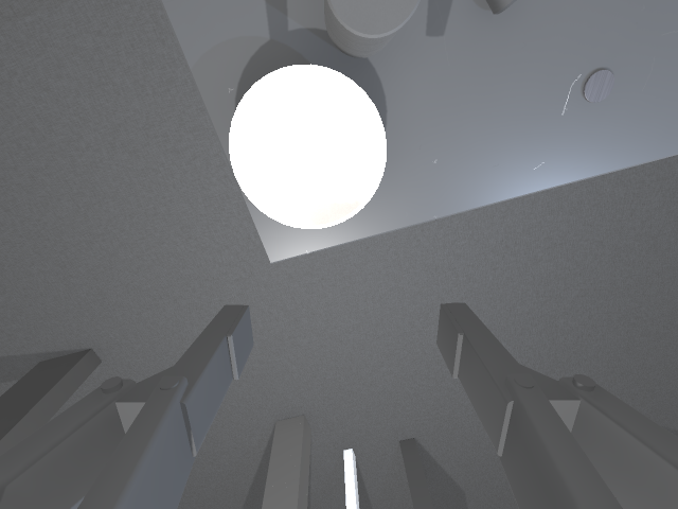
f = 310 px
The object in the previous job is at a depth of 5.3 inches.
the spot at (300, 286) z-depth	49.3 inches
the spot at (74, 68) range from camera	36.2 inches
